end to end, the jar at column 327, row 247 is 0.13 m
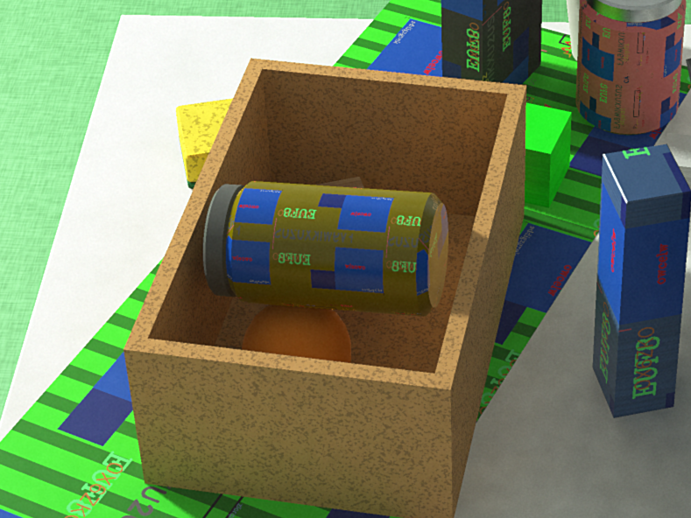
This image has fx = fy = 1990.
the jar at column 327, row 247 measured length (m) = 0.13
